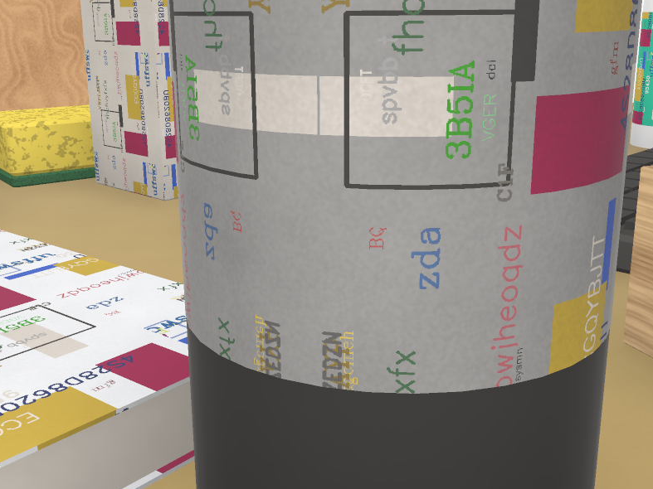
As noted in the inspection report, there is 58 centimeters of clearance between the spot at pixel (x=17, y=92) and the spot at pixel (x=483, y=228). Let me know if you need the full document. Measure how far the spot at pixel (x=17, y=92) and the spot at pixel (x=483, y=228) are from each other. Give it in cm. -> 58
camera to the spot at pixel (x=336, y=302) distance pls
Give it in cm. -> 8.9
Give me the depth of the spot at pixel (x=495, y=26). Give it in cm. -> 8
